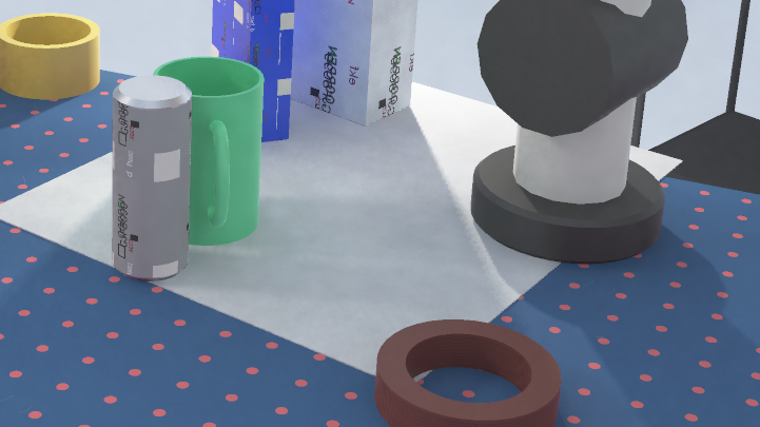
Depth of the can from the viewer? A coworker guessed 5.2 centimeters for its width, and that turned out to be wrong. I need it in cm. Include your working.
Actual span ≈ 5.1 cm
Opposite edges: (113, 177), (189, 178)
Apparent span = √((189 − 113)² + (178 − 177)²) = 76 px
Focal length ≈ 1550 px
Distance = focal length × actual span ÷ apparent span = 1550 × 5.1 ÷ 76 = 104.0 cm
